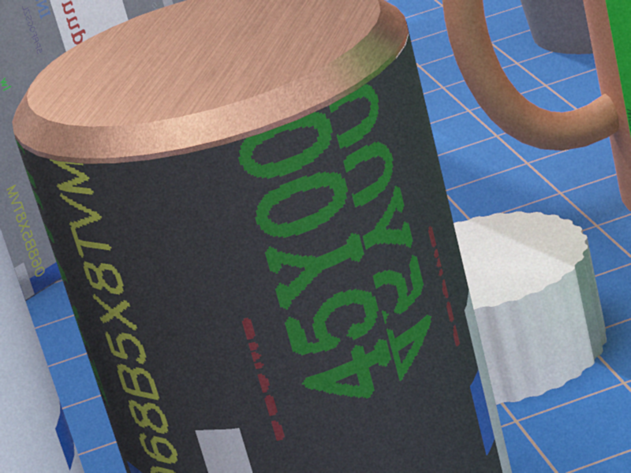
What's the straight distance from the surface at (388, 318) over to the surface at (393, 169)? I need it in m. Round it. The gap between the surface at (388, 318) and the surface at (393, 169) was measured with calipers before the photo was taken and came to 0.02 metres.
0.02 metres
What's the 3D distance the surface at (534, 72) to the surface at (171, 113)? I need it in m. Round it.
0.23 metres
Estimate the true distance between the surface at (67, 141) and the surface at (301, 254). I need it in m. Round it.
0.03 metres
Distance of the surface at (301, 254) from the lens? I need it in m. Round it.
0.24 metres
